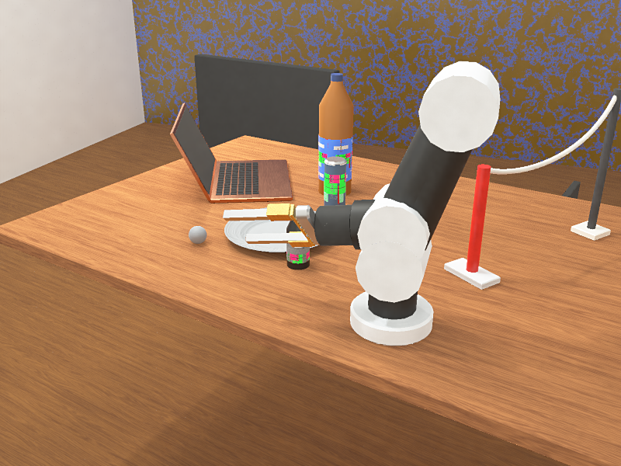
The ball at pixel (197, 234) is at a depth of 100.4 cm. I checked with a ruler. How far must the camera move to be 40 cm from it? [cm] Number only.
60.4
